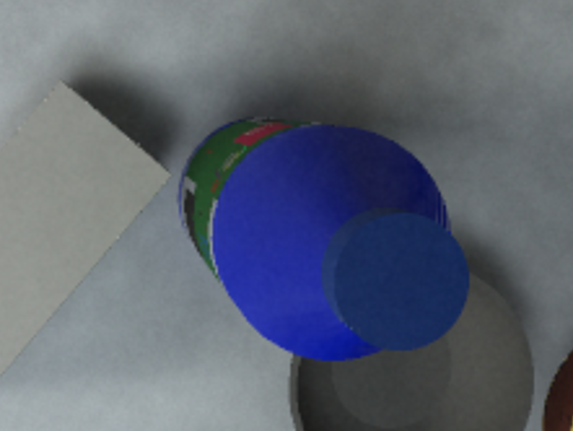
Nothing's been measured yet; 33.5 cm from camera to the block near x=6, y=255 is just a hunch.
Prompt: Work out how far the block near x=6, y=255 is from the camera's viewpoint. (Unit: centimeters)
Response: 37.9

